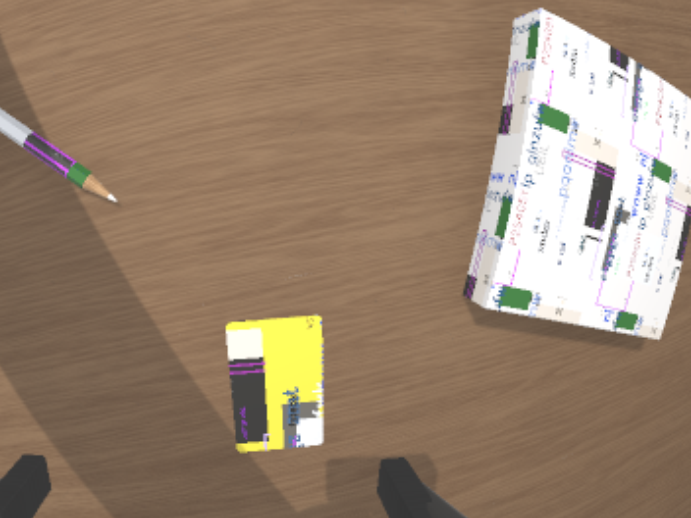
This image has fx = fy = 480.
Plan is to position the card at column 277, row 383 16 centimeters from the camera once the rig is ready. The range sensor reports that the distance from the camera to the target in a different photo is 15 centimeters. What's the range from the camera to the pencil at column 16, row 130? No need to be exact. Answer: 20 centimeters.
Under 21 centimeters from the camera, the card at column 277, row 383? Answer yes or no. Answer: No.
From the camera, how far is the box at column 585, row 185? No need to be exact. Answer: 26 centimeters.
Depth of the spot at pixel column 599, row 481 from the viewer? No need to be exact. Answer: 37 centimeters.
